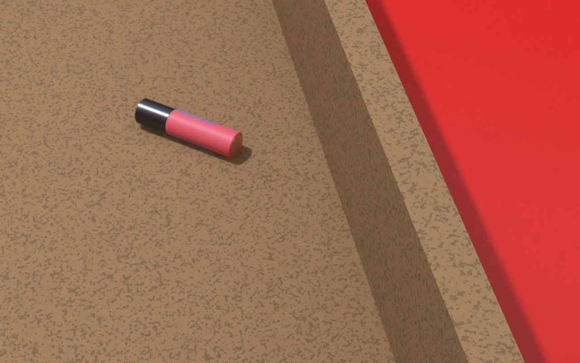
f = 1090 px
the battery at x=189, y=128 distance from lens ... 424 mm
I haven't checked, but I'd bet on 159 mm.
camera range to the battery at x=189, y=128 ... 424 mm
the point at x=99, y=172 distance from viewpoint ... 421 mm
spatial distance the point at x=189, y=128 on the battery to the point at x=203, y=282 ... 70 mm
